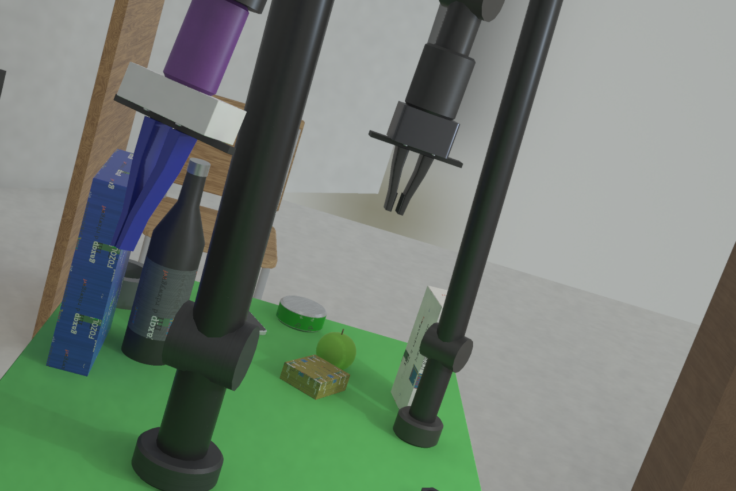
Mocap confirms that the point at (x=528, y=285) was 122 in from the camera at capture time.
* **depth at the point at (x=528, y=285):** 122 in
